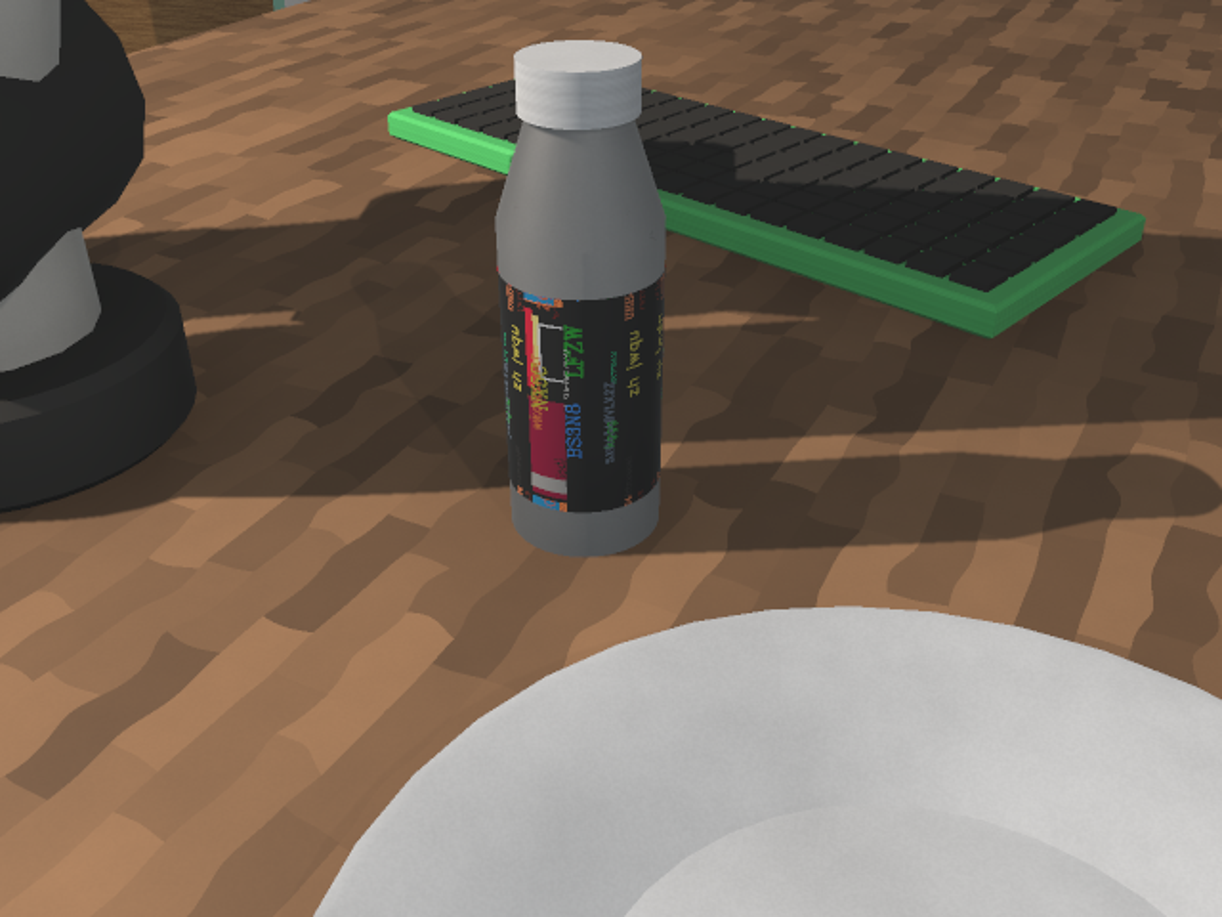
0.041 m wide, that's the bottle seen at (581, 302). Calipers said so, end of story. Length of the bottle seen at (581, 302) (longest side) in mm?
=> 135
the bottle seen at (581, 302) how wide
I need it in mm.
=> 41
